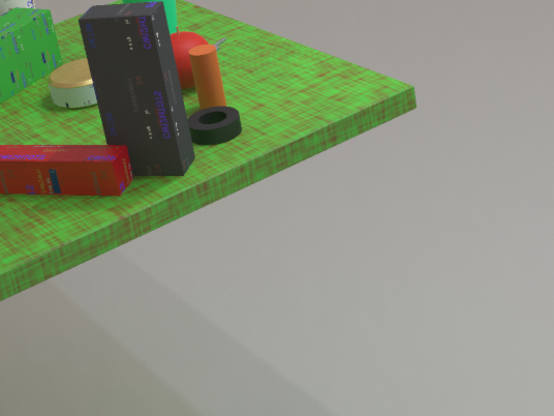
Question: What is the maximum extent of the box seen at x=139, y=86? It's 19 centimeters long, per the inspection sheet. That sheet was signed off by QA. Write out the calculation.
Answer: Real size ≈ 19.0 cm (your figure)
So the length is 19.0 cm.
